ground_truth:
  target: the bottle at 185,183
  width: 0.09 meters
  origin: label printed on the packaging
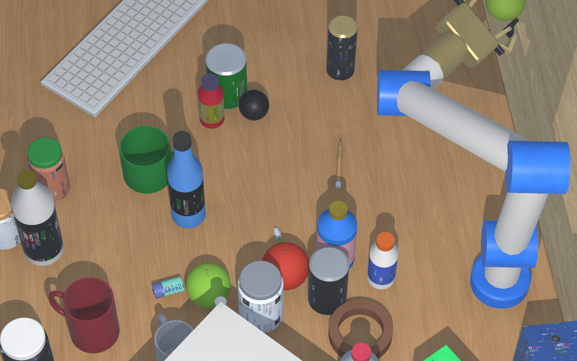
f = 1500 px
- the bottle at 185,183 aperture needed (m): 0.09
